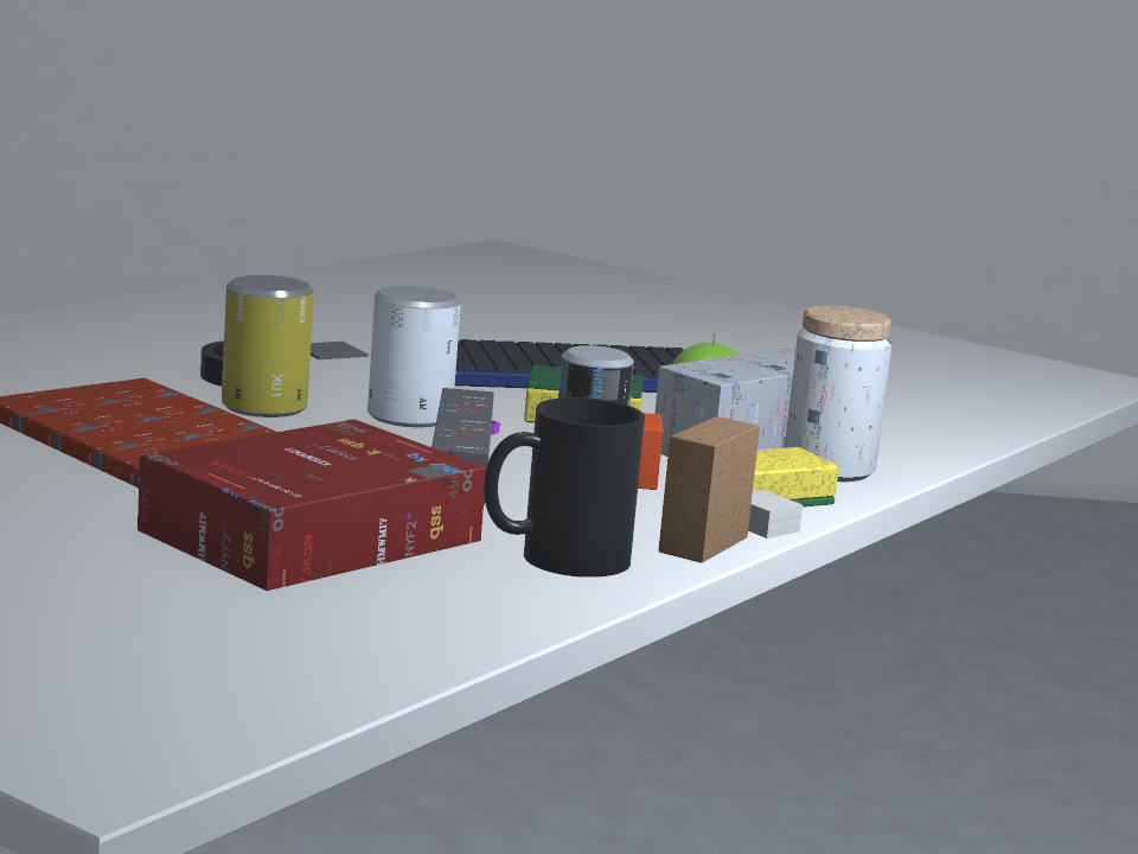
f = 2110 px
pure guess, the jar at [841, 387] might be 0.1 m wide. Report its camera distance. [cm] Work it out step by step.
Real span ≈ 7.7 cm
Edges: (792, 387), (885, 399)
Apparent span = √((885 − 792)² + (399 − 387)²) = 94 px
Distance from the camera = focal length × real span / apparent span = 2110 × 7.7 / 94 = 172.8 cm
